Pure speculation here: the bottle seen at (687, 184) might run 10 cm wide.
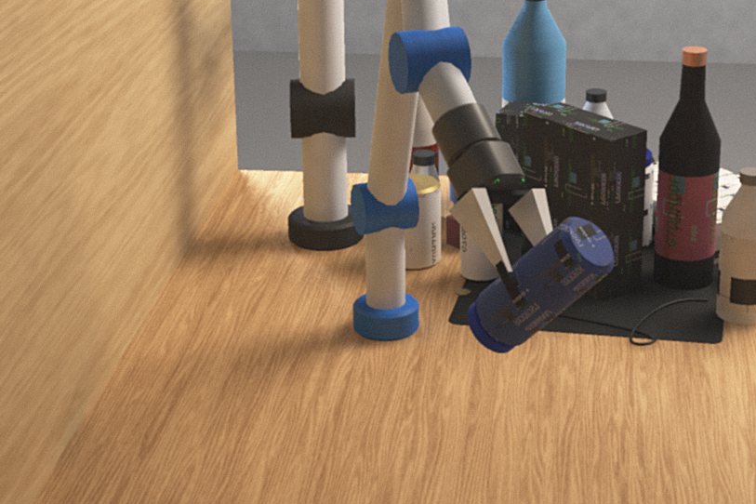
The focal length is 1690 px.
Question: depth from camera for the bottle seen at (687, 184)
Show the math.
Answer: Real size ≈ 7.4 cm
Edges: (658, 166), (719, 169)
Size in the image = √((719 - 658)² + (169 - 166)²) = 61 px
Distance = focal length · real size / size in the image = 1690 · 7.4 / 61 = 205.0 cm
